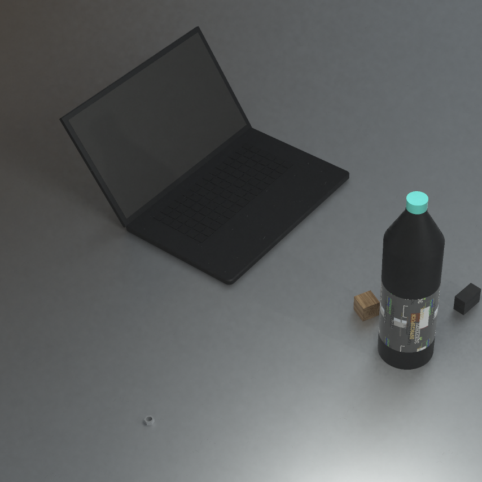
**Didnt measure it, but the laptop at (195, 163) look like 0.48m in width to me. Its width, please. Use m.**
Around 0.4m

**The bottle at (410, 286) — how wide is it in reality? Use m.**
Around 0.09m

